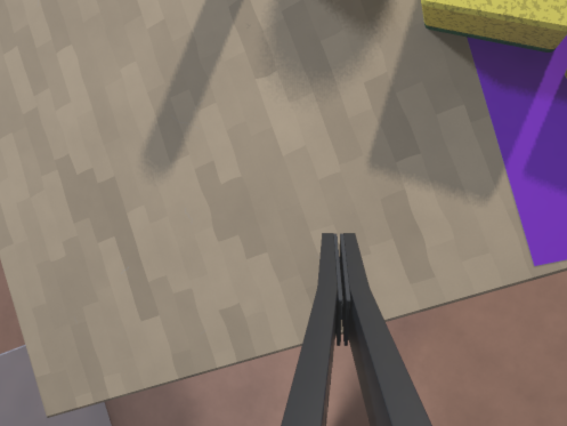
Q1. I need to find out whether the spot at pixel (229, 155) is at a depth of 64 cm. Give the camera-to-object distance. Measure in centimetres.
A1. 31.2

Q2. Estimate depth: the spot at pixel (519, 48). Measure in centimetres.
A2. 24.6

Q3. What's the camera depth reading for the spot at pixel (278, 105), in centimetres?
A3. 29.8

